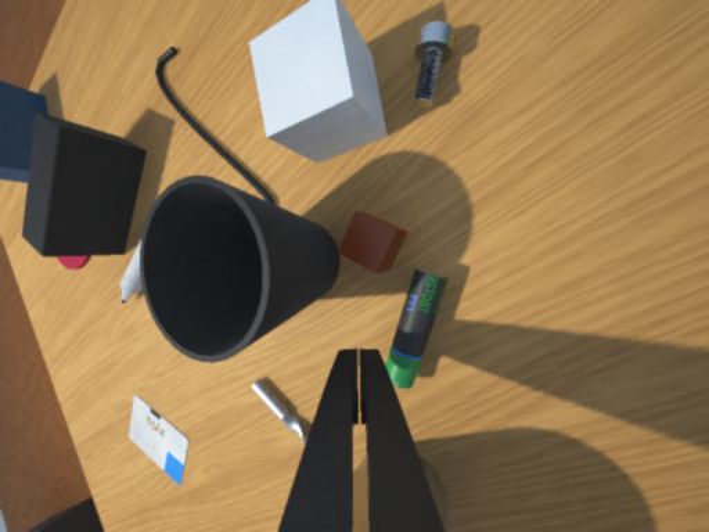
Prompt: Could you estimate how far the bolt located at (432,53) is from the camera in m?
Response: Estimated at 0.138 m.

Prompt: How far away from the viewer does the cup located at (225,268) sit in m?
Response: That's 0.169 m.

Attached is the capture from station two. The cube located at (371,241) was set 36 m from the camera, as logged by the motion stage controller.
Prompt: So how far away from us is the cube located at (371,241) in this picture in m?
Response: It looks closer to 0.145 m, so I'd double-check that 36 m.

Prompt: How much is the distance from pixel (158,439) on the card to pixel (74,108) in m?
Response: roughly 0.362 m

